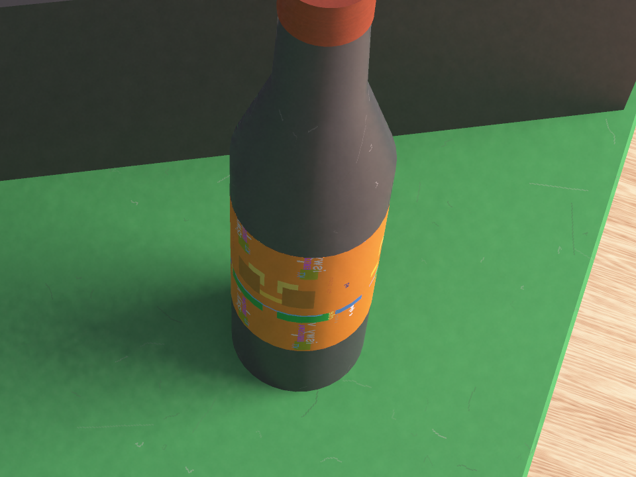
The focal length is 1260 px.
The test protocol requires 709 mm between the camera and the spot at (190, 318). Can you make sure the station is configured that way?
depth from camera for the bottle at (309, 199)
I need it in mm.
Around 427 mm.
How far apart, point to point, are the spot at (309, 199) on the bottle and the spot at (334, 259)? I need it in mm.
Around 37 mm.
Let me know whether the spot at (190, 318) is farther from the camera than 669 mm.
No.
